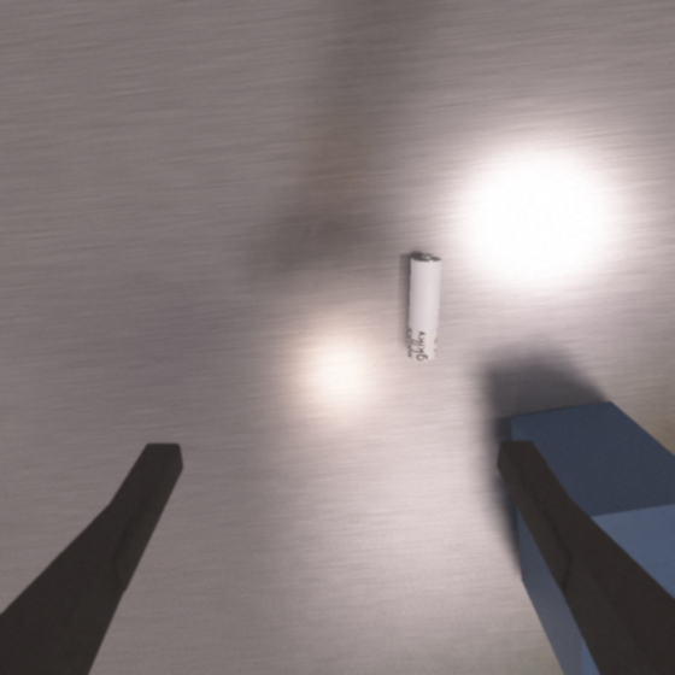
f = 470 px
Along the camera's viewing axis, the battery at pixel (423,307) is 0.223 meters out.
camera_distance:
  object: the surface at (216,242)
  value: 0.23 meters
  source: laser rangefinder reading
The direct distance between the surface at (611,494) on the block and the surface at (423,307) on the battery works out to 0.114 meters.
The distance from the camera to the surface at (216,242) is 0.23 meters.
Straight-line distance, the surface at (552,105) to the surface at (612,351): 0.131 meters.
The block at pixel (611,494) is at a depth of 0.2 meters.
